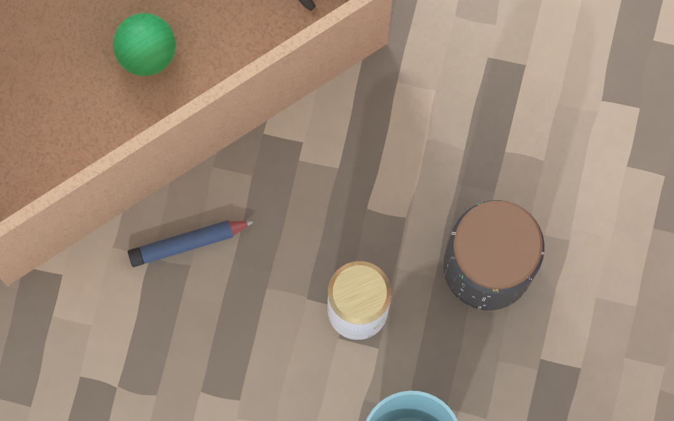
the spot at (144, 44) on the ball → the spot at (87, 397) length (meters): 0.31
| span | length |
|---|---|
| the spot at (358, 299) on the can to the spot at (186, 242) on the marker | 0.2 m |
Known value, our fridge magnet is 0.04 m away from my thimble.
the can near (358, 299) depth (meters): 2.24
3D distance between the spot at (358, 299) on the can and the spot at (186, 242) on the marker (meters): 0.2
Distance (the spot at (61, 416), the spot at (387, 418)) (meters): 0.28
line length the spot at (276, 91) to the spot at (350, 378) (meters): 0.26
